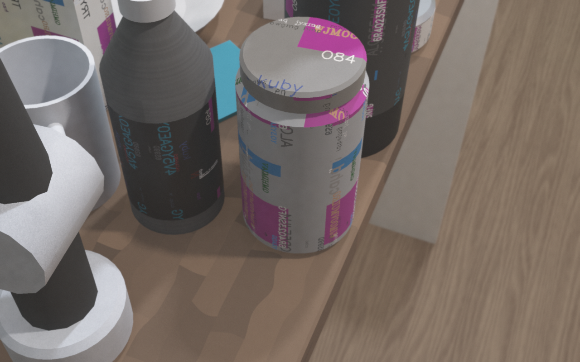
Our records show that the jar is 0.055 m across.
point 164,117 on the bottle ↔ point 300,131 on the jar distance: 0.061 m
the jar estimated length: 0.114 m
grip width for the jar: 0.055 m
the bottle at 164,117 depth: 0.317 m
